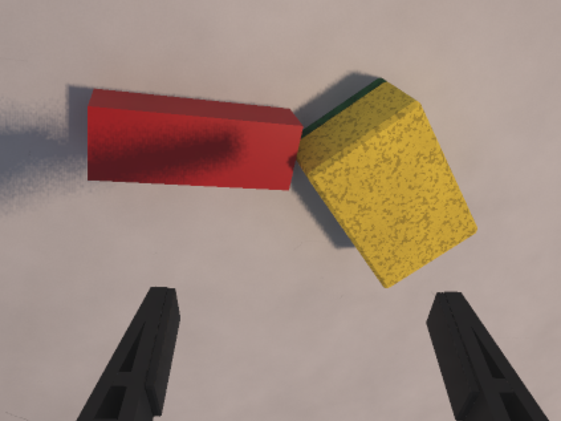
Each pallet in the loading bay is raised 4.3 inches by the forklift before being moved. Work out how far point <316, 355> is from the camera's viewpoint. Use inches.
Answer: 12.6 inches
